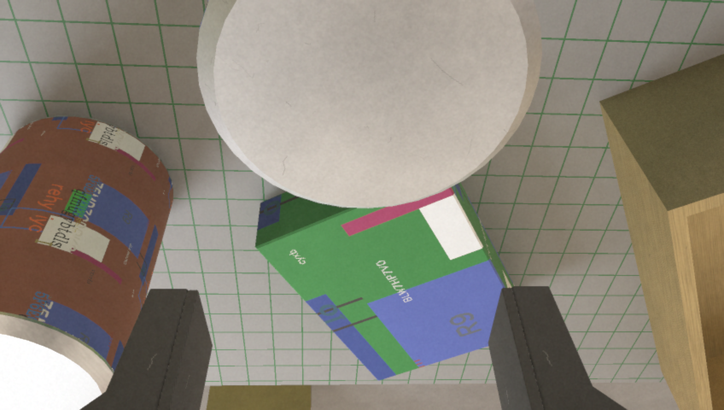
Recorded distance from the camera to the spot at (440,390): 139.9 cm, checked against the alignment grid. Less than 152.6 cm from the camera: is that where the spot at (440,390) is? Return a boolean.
True
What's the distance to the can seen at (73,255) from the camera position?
16.6 cm.
